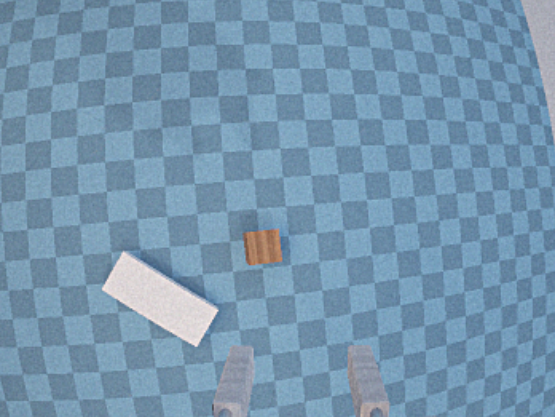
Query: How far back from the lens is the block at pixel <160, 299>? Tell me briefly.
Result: 11 inches from the camera.
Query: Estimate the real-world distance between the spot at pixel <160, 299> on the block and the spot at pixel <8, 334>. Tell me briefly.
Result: I get 5 inches.
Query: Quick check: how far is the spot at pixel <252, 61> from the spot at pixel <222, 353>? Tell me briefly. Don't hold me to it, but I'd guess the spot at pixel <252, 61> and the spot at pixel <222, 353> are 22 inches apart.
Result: About 9 inches, straight-line.
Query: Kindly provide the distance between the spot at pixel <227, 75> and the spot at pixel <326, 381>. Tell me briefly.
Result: Looks like 10 inches.
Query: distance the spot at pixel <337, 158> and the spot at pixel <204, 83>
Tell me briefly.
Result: Estimated: 5 inches.
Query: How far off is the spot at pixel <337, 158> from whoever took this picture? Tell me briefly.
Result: Its depth is about 13 inches.
